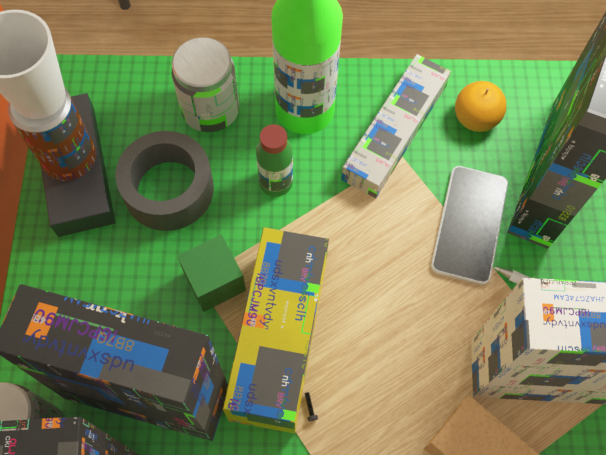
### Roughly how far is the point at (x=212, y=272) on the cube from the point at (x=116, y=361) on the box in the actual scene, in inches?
Roughly 8.9 in.

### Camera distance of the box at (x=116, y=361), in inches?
Roughly 25.1 in.

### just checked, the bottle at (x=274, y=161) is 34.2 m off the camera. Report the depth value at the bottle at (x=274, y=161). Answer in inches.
It looks closer to 34.2 in, so I'd double-check that 34.2 m.

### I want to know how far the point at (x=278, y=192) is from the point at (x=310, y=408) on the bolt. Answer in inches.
Roughly 10.3 in.

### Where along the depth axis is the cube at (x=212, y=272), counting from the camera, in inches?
Roughly 33.3 in.

